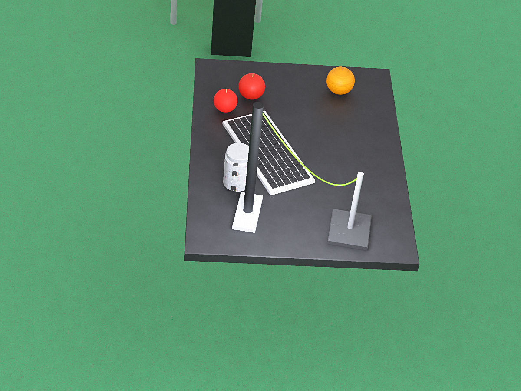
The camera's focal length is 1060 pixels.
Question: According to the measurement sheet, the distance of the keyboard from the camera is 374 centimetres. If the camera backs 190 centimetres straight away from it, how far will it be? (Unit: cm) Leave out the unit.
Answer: 564

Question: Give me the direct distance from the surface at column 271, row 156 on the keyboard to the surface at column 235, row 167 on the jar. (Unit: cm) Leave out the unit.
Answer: 24

